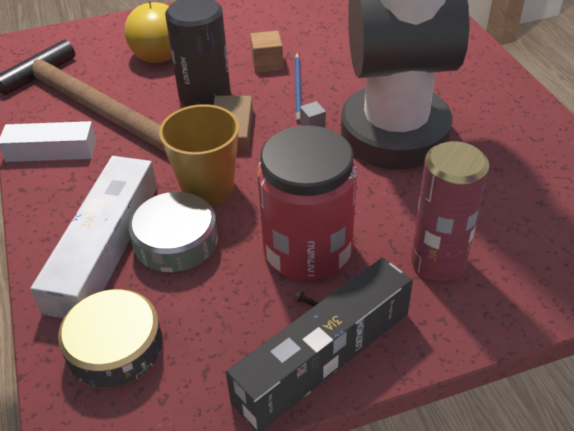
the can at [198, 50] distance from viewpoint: 82 cm
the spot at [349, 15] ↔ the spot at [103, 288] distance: 38 cm
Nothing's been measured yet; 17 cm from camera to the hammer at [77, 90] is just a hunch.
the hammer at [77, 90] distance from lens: 88 cm
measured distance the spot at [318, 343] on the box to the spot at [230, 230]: 20 cm
